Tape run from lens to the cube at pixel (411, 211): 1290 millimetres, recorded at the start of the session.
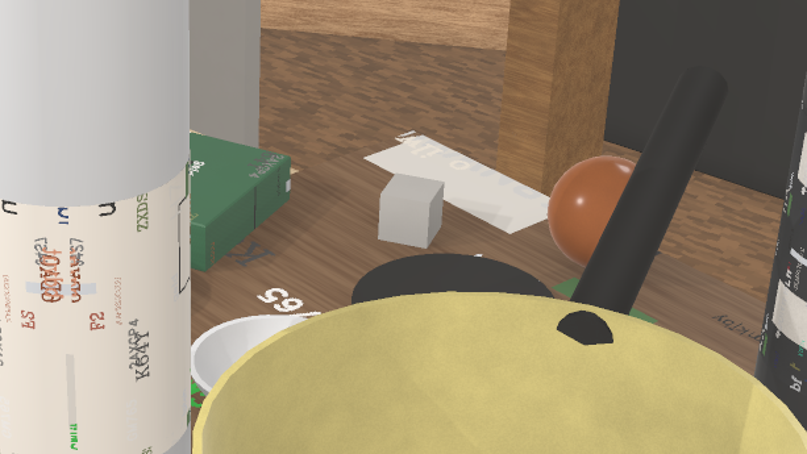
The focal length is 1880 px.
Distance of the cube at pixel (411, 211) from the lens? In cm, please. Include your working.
Distance ≈ 129.0 cm (from the question)
There's nothing to calculate: the depth is 129.0 cm.
